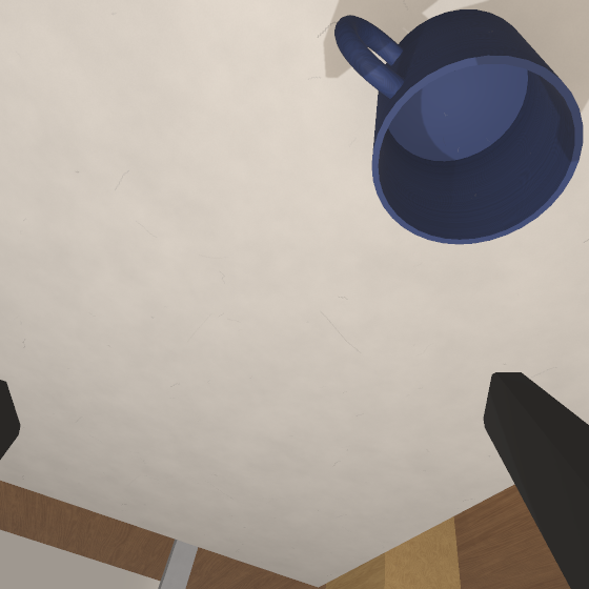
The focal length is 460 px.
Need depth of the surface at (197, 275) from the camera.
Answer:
~404 mm
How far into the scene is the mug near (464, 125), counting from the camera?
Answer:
~280 mm
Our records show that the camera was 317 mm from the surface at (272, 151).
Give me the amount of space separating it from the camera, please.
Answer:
317 mm
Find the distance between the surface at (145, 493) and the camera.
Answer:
~738 mm
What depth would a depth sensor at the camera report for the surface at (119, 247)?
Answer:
~399 mm
